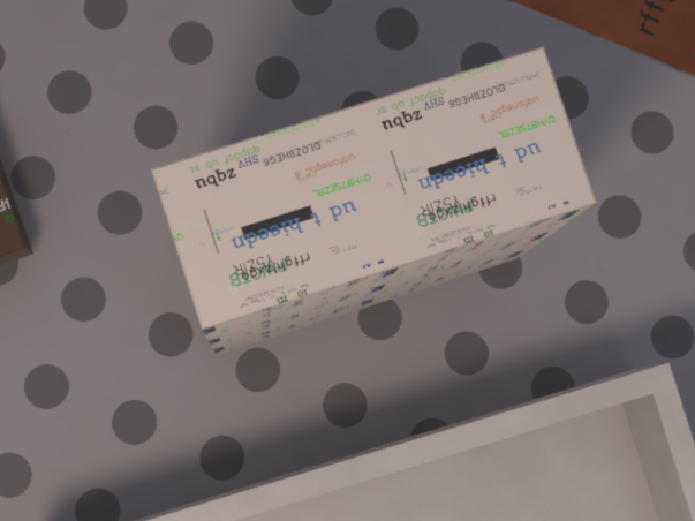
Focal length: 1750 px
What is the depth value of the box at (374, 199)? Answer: ~65 centimeters
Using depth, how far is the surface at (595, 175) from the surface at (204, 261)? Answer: ~28 centimeters
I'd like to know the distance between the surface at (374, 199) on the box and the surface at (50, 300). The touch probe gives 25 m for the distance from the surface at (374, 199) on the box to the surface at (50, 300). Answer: That 25 m doesn't fit this picture. I'd estimate 25 centimeters.
